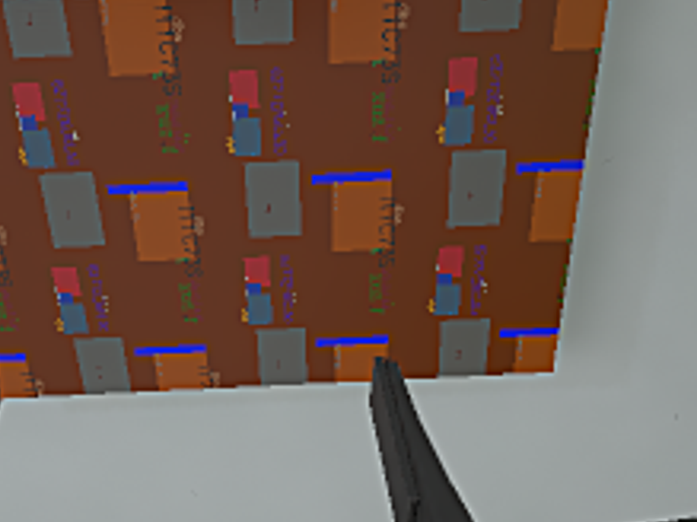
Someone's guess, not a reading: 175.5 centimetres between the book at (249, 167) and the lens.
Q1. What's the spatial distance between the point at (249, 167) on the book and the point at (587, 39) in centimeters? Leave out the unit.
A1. 10.8

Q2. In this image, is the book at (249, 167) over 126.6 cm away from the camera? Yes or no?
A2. No

